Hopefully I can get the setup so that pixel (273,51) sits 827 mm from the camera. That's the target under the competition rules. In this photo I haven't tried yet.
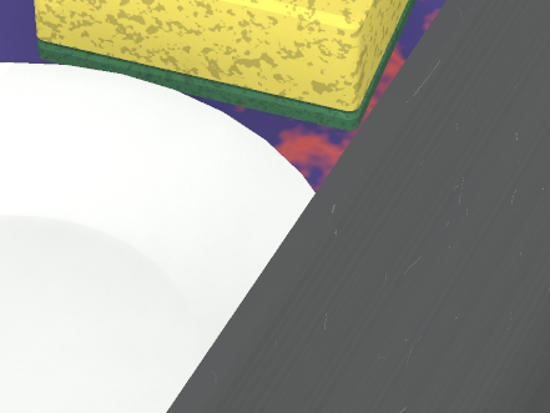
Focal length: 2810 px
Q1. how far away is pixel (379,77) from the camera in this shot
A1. 734 mm

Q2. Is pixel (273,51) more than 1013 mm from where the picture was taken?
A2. no

